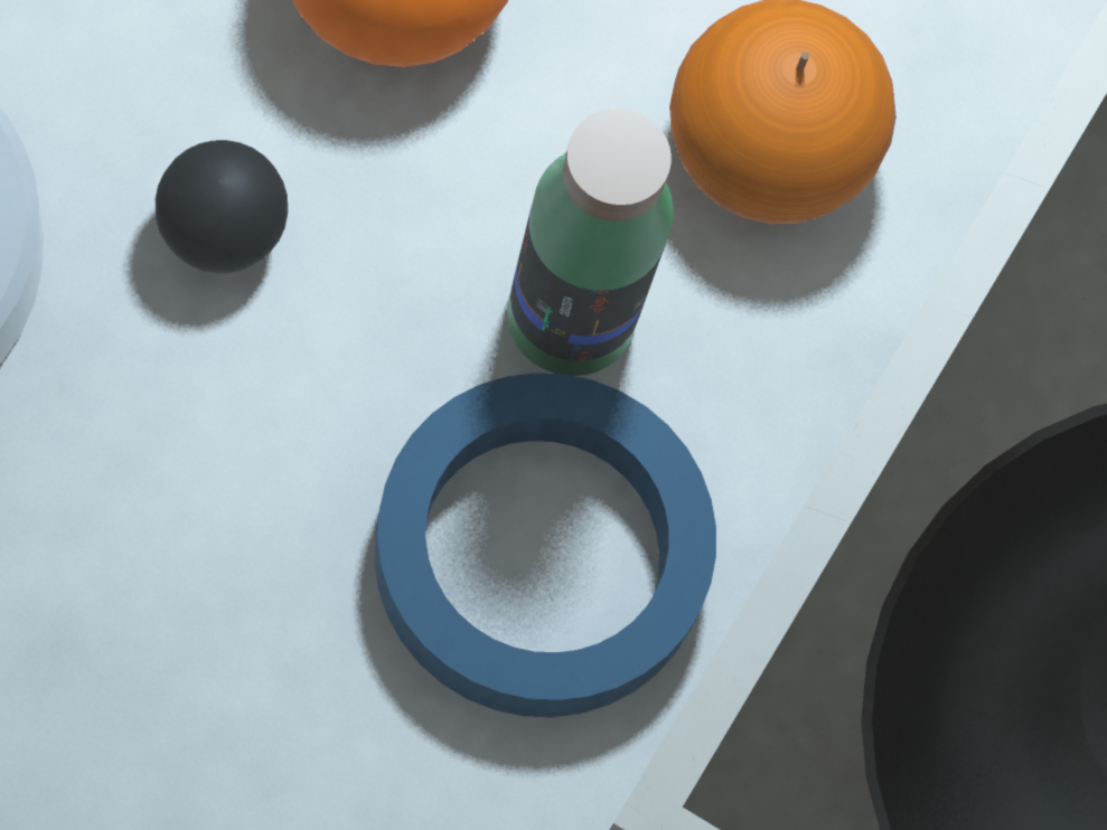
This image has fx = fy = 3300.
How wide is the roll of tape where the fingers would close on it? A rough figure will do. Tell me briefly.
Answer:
In reality, the roll of tape is 10 cm wide.
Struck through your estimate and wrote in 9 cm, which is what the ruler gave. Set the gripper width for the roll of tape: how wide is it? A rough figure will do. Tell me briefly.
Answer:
Edge to edge, the roll of tape spans 9 cm.
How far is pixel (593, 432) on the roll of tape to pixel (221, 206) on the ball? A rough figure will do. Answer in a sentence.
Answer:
The distance from pixel (593, 432) on the roll of tape to pixel (221, 206) on the ball is 12 cm.
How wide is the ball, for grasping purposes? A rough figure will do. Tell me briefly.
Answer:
The ball has a width of 4 cm.
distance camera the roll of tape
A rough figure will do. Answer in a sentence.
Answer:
The z-distance from the camera to the roll of tape is 89 cm.
